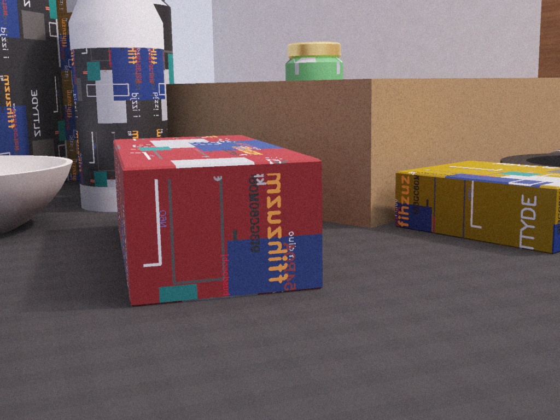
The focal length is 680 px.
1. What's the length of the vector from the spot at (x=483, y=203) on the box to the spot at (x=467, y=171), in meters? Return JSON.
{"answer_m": 0.034}
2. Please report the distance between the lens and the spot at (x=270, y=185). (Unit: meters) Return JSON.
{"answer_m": 0.234}
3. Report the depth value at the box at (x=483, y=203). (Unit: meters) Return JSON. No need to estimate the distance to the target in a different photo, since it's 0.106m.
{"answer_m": 0.31}
